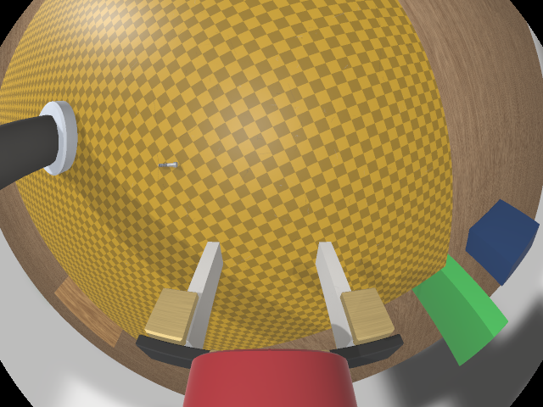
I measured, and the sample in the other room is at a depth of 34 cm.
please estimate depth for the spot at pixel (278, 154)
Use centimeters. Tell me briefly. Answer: The spot at pixel (278, 154) is at a depth of 15 cm.
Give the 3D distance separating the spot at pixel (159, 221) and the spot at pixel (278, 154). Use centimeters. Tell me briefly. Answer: Between the spot at pixel (159, 221) and the spot at pixel (278, 154), the distance is 13 cm.
